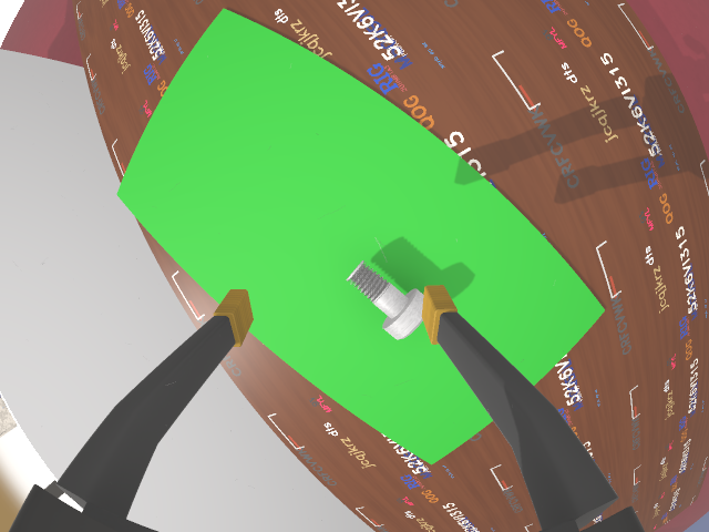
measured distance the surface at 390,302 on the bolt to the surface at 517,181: 13.5 cm
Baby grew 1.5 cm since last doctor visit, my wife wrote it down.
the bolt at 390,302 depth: 21.5 cm
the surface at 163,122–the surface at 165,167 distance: 4.8 cm
